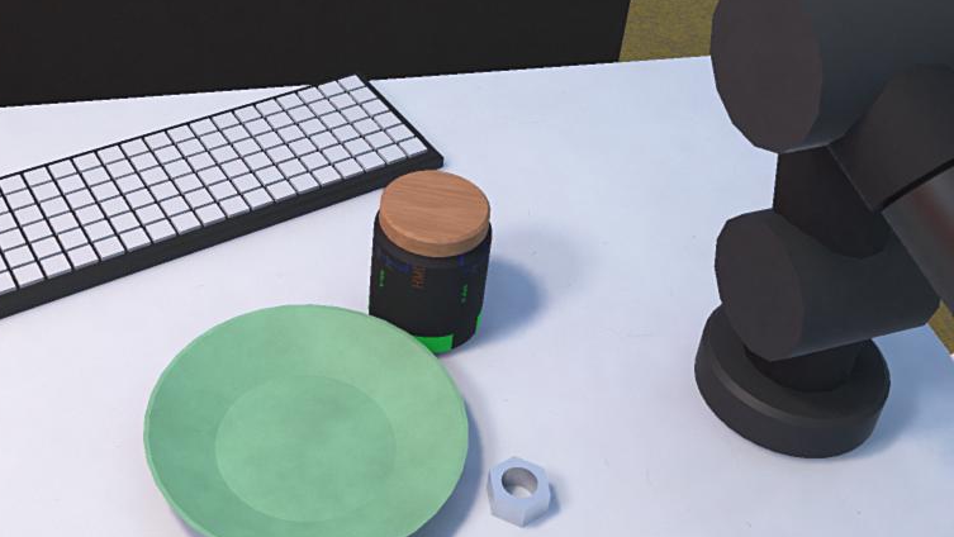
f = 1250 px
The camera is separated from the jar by 764 millimetres.
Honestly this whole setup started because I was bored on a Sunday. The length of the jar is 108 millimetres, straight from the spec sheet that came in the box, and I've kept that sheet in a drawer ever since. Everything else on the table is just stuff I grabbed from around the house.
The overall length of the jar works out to 108 millimetres.
